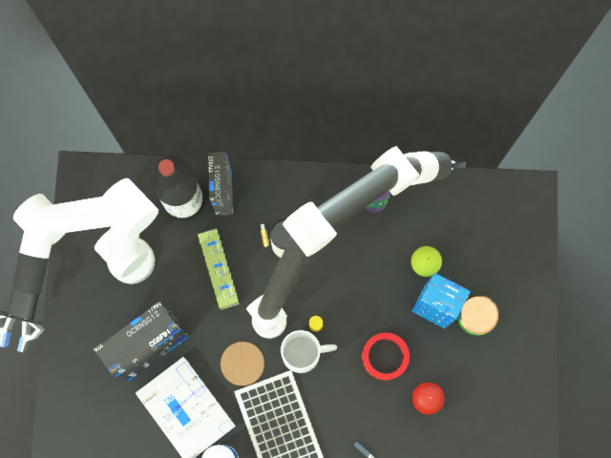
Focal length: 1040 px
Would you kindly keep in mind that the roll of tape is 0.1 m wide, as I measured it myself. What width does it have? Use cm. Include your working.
Physical size ≈ 10.0 cm (given)
Answer: 10.0 cm
